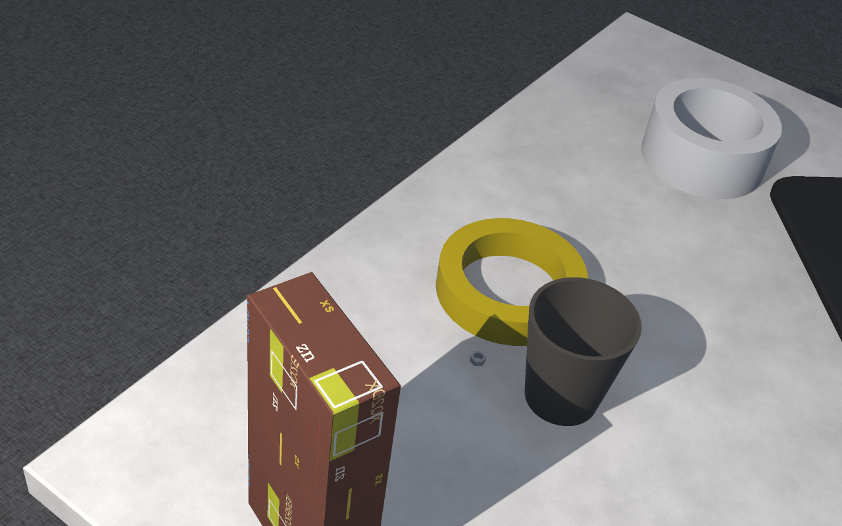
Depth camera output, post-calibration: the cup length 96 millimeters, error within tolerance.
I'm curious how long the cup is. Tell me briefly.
96 millimeters.

